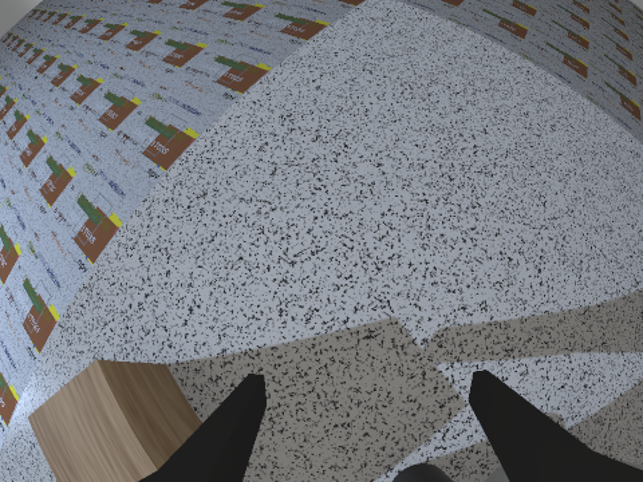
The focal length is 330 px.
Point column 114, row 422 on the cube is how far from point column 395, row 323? 12.1 cm
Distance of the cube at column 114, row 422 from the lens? 8.1 cm
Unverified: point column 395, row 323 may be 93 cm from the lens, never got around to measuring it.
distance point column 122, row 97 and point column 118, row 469 141.2 cm
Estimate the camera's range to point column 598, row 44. 119.5 cm
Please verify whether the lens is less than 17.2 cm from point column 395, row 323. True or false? true
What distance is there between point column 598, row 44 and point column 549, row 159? 214 cm
